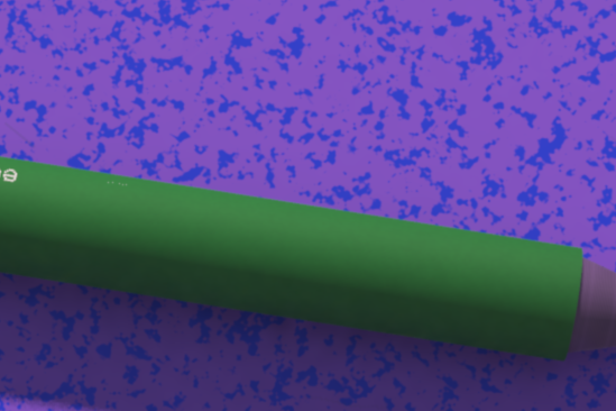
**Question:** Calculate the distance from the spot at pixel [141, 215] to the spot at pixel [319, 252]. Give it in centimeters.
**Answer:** about 2.4 centimeters

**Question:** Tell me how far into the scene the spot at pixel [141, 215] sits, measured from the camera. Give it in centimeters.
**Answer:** about 43.2 centimeters

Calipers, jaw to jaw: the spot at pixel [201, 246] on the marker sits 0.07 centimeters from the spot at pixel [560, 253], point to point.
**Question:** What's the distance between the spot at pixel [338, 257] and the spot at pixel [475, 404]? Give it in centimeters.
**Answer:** about 3 centimeters

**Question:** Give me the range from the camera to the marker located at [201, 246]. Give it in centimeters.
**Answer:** about 43.1 centimeters

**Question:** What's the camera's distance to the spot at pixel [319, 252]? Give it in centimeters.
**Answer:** about 43.1 centimeters

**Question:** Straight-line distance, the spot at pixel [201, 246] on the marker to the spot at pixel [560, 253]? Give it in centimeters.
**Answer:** 0.07 centimeters can't be right. It looks like about 4.8 centimeters.

